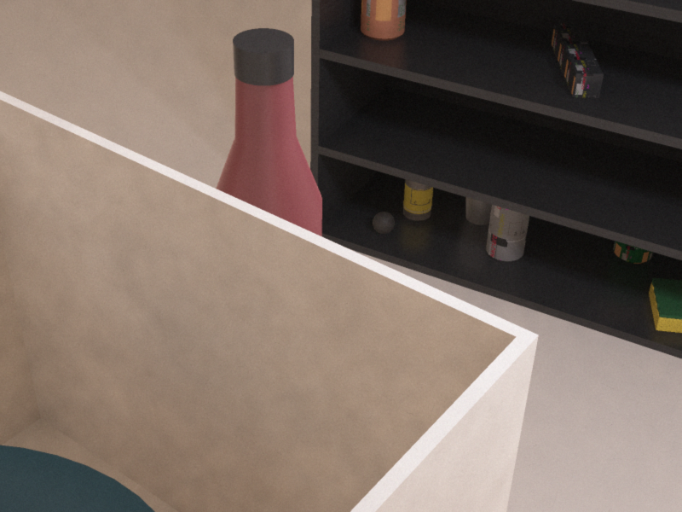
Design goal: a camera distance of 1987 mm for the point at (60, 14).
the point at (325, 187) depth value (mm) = 1779
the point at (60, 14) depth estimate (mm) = 2622
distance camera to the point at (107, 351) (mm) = 503
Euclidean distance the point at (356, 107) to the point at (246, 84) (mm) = 1324
